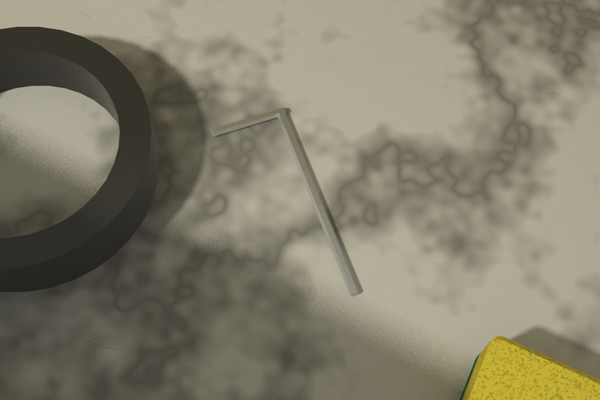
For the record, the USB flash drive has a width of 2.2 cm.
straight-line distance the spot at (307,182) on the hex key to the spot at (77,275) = 9 cm
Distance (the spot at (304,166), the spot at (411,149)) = 4 cm
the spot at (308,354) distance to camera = 30 cm
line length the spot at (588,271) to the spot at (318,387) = 11 cm
